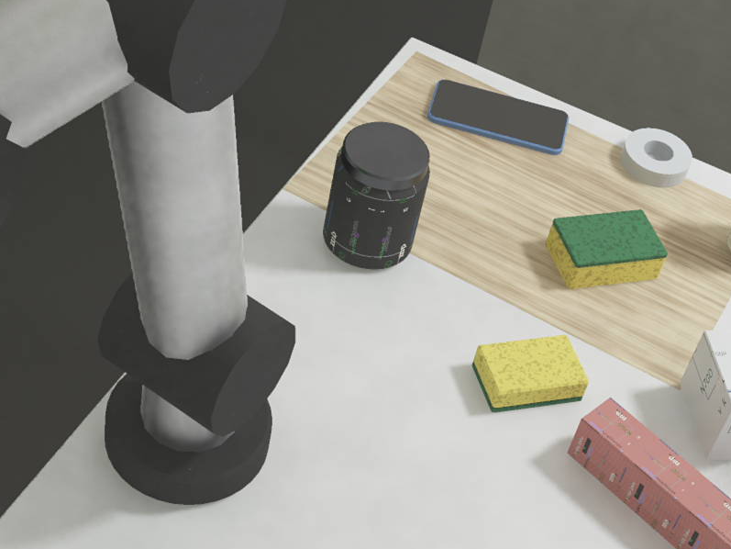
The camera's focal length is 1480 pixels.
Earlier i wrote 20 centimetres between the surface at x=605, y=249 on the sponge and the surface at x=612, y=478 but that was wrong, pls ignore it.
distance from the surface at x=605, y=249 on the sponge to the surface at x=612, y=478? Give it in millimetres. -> 252 mm.
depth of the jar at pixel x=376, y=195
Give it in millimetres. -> 1298 mm.
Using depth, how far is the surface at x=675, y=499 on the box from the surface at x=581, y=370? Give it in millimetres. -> 156 mm.
